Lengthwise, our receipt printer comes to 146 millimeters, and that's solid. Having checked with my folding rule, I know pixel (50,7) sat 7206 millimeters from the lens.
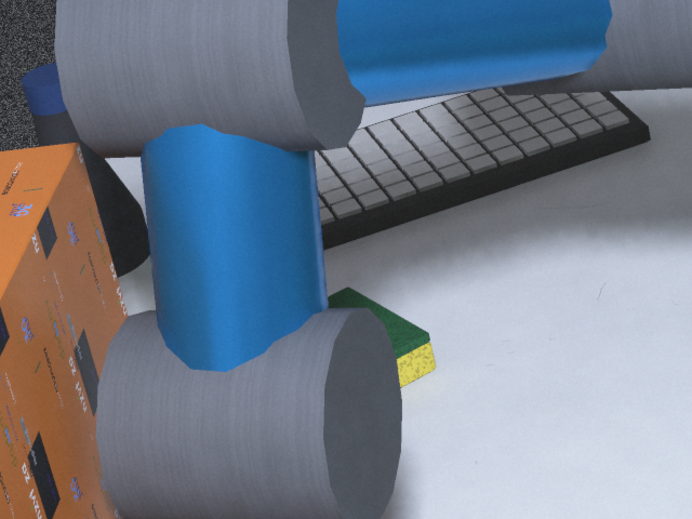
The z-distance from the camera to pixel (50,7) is 7206 millimeters.
